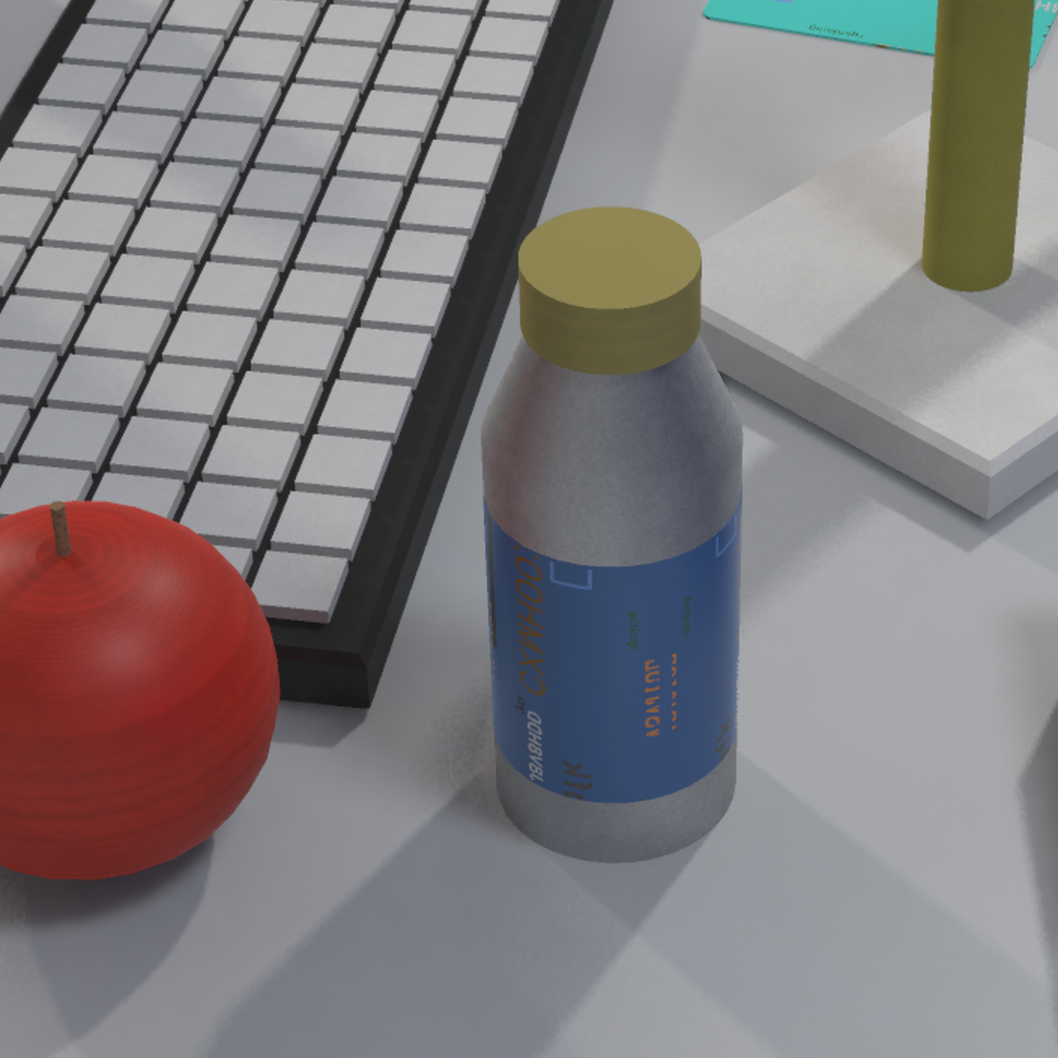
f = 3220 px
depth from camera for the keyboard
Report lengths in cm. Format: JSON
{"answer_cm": 71.9}

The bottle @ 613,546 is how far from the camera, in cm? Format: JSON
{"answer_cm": 53.5}

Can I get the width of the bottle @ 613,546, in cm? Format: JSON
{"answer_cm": 4.3}

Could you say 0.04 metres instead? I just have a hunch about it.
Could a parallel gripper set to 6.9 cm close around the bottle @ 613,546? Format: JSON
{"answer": true}

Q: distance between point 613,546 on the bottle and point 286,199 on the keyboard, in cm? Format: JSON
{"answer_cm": 21.6}

